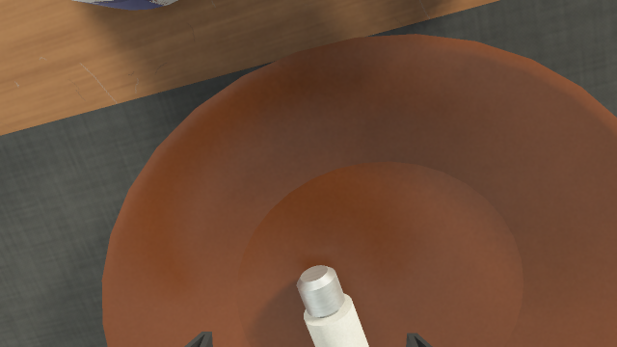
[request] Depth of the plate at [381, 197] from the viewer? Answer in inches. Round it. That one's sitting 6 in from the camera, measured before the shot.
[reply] 6
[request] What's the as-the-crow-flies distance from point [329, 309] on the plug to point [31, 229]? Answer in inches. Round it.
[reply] 4
